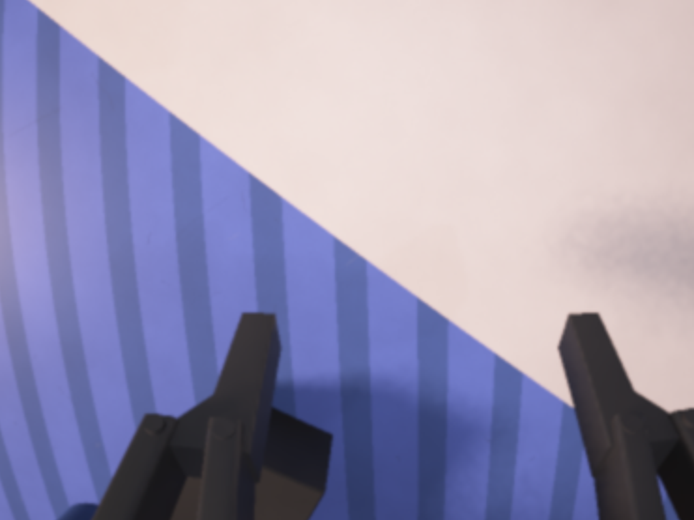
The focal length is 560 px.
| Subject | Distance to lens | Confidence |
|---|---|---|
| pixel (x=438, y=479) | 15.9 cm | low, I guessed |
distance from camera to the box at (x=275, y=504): 18.1 cm
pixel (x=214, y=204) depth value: 20.2 cm
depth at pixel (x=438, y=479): 22.2 cm
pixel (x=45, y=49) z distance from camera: 19.2 cm
